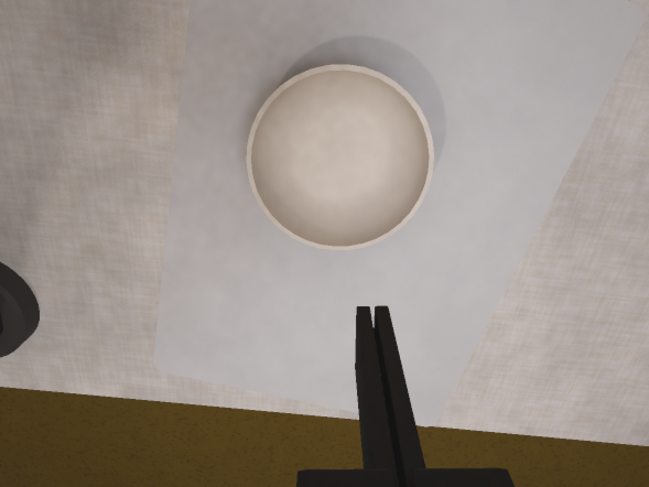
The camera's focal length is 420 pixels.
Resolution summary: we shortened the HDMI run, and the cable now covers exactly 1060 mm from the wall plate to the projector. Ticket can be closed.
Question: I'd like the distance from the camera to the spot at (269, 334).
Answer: Approx. 353 mm.

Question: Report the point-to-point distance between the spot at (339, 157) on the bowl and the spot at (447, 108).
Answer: Approx. 76 mm.

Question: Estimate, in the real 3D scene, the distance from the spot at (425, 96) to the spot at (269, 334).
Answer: Approx. 218 mm.

